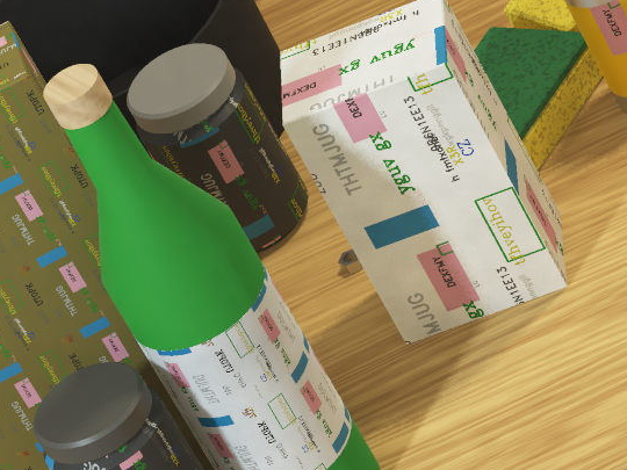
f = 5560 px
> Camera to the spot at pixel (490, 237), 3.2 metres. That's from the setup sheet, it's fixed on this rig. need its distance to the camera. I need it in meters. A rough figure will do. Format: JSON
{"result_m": 3.2}
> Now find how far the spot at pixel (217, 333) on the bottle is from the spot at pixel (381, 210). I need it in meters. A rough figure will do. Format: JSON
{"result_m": 0.2}
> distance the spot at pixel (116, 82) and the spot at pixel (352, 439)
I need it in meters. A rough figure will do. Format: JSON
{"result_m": 0.5}
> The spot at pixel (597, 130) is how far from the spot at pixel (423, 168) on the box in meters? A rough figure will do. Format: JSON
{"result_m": 0.2}
